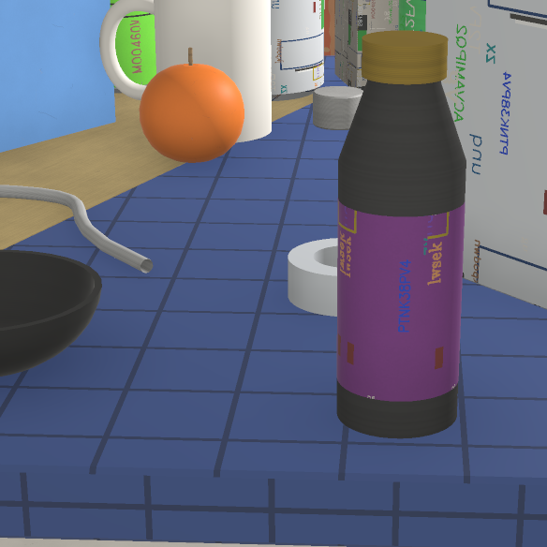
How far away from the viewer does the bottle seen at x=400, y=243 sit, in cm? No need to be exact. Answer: Somewhere near 55 cm.
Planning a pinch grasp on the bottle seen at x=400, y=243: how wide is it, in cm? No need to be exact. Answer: About 4 cm.
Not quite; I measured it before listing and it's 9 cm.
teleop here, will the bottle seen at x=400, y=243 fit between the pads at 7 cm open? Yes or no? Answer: no
